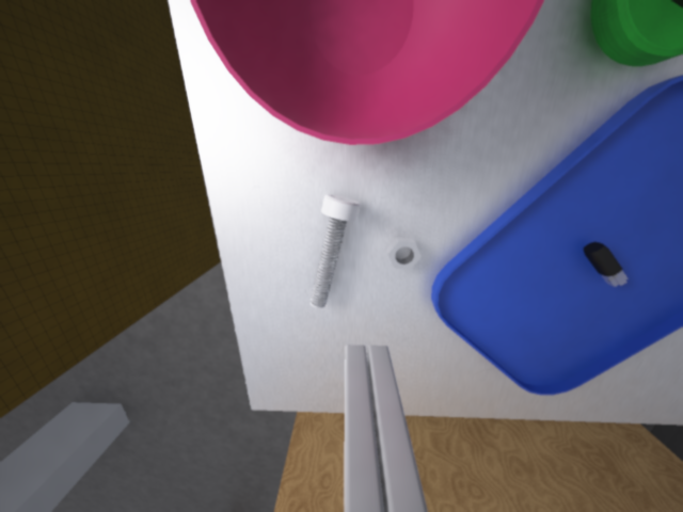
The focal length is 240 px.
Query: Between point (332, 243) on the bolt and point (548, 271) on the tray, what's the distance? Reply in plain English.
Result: As the crow flies, point (332, 243) on the bolt to point (548, 271) on the tray is 7.9 in.
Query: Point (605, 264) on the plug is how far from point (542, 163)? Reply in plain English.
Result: The distance from point (605, 264) on the plug to point (542, 163) is 4 in.
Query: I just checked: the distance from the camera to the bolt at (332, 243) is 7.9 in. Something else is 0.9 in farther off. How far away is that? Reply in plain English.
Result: Going by the figure you gave, it's 8.8 in.
